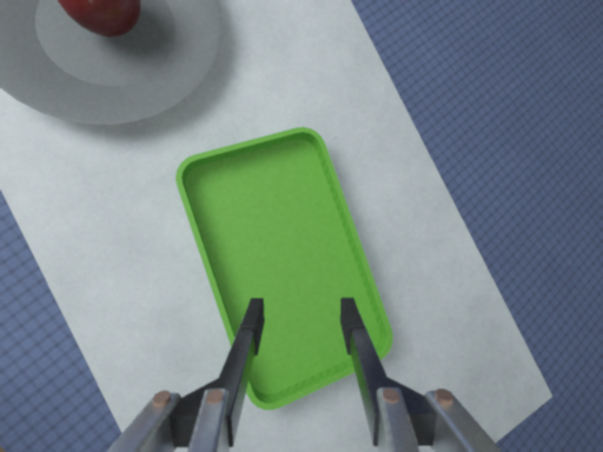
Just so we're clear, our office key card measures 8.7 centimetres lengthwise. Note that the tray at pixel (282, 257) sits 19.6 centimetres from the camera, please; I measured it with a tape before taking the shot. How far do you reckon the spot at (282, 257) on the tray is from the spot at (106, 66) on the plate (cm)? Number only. 16.5
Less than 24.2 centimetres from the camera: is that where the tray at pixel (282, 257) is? yes
